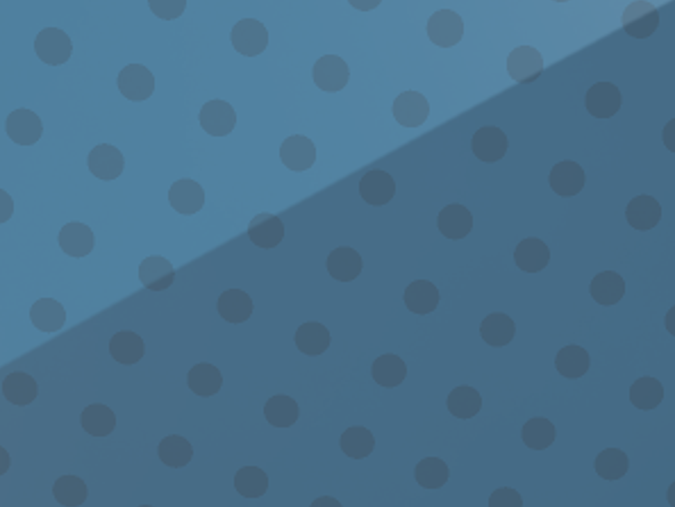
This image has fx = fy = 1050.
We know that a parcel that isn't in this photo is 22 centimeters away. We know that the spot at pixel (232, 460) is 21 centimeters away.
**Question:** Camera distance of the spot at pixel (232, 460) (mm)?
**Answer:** 210

